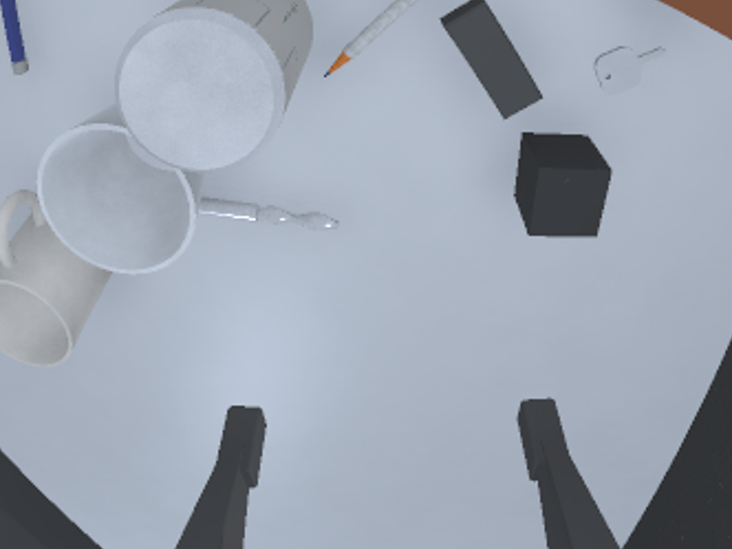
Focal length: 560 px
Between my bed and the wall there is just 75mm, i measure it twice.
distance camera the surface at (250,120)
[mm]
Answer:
217mm
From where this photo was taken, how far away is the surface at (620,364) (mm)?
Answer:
466mm
